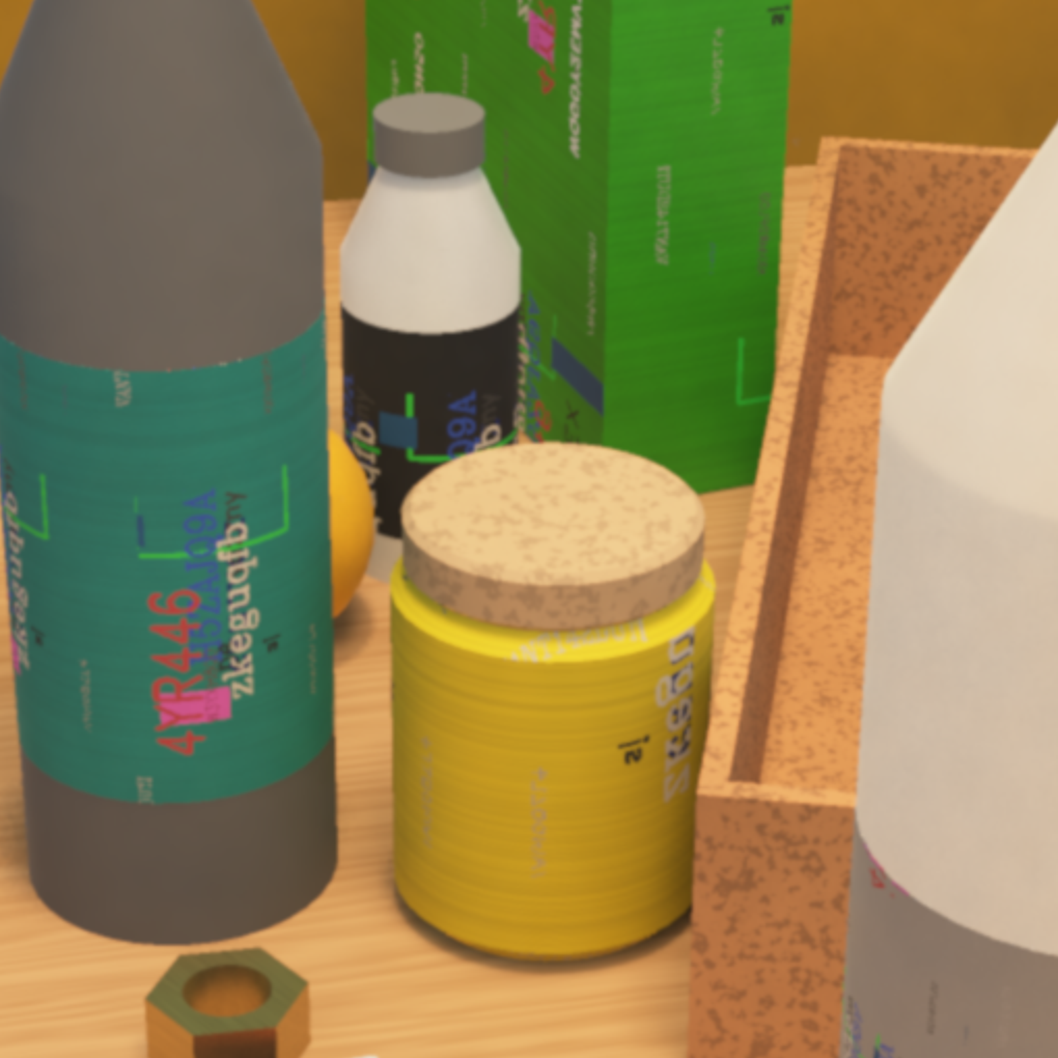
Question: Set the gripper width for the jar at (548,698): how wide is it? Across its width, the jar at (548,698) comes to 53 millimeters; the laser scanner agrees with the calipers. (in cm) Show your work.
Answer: Actual size ≈ 5.3 cm (given)
Answer: 5.3 cm
